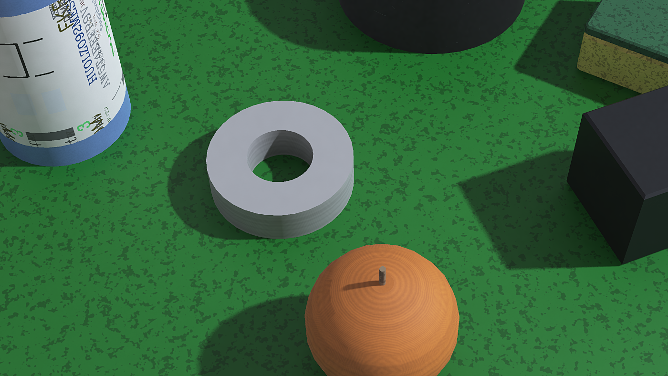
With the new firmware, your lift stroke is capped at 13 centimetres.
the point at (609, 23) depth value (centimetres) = 54
